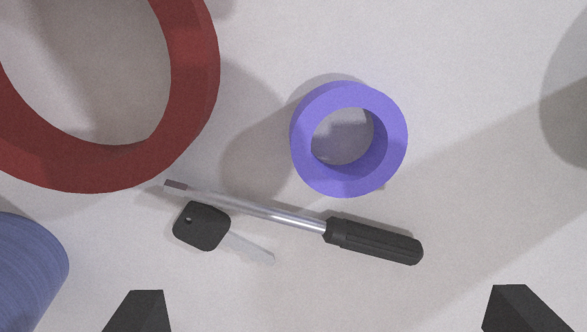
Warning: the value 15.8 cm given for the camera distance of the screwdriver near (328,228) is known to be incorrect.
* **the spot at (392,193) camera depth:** 15.2 cm.
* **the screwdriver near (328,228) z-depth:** 14.4 cm.
